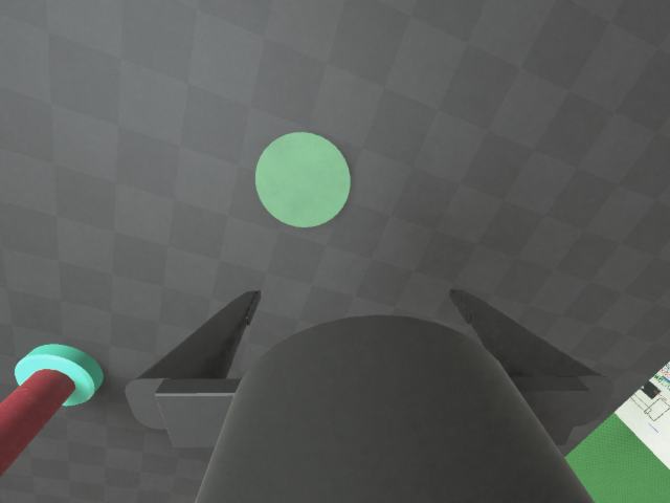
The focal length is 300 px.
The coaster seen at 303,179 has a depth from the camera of 29.1 centimeters.
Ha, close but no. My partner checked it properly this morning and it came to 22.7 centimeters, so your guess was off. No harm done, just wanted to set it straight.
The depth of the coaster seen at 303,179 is 22.7 centimeters.
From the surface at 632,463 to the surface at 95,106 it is 224.6 centimeters.
